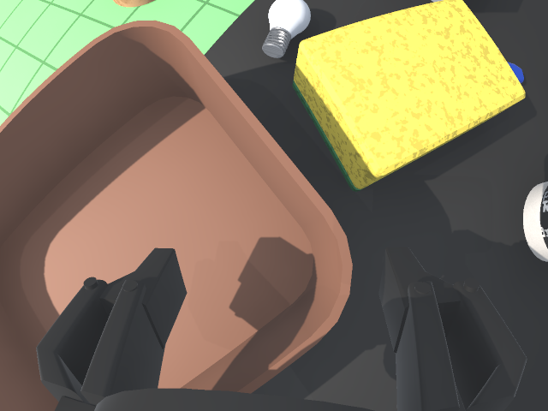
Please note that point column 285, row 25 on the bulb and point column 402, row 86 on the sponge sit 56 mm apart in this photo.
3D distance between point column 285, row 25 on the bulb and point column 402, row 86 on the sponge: 56 mm
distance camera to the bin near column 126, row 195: 124 mm
